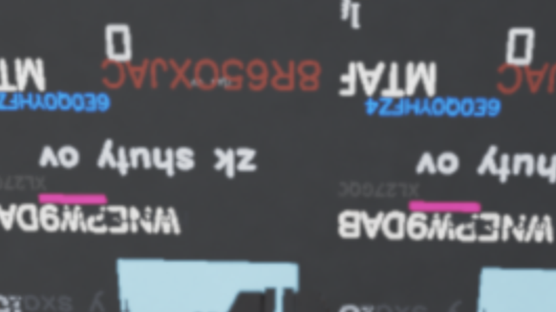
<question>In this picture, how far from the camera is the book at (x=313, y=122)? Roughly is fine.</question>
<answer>6 inches</answer>
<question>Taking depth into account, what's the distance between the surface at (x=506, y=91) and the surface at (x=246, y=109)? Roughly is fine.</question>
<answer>2 inches</answer>
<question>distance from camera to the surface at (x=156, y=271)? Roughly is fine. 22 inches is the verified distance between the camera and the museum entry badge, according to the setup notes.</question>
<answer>7 inches</answer>
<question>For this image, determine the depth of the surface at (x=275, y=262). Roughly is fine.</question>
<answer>7 inches</answer>
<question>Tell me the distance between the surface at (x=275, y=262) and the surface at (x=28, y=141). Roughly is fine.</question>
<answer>2 inches</answer>
